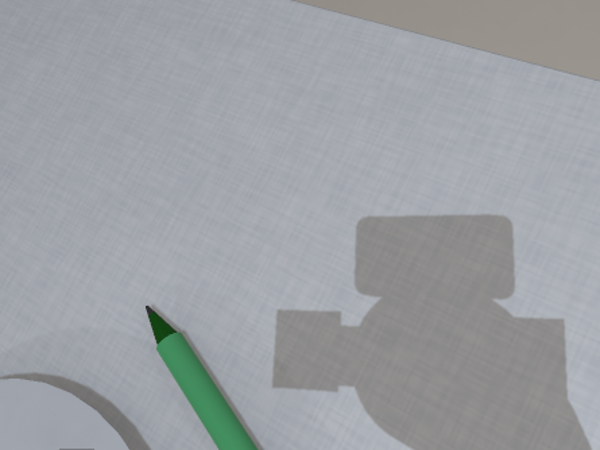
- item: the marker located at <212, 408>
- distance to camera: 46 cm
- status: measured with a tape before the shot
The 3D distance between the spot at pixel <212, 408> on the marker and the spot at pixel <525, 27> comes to 178.5 cm.
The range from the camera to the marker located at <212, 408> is 46 cm.
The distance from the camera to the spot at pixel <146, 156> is 58.1 cm.
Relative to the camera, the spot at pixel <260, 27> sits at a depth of 58.5 cm.
